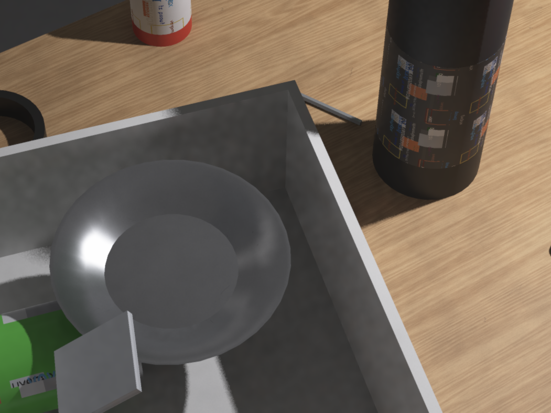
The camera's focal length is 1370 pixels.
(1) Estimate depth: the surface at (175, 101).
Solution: Roughly 116.1 cm
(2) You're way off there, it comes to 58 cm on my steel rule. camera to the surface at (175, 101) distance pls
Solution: 58 cm
